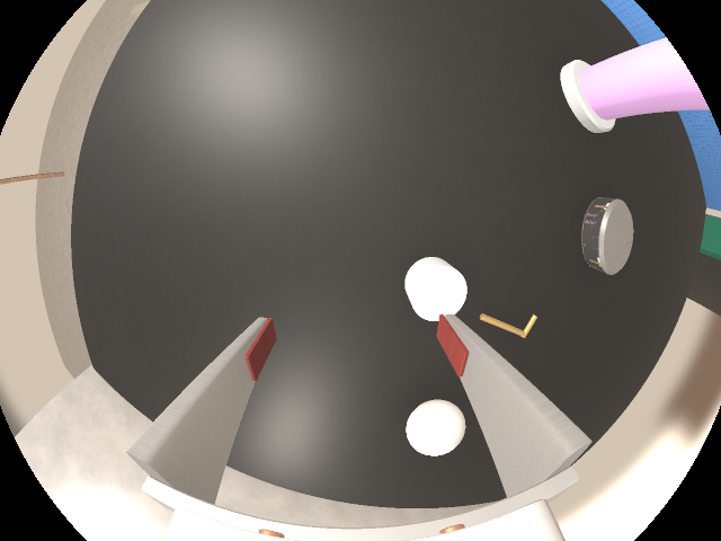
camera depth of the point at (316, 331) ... 22 centimetres.
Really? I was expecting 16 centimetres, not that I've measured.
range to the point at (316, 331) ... 22 centimetres.
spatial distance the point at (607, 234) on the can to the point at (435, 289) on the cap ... 20 centimetres.
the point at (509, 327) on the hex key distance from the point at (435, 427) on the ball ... 12 centimetres.
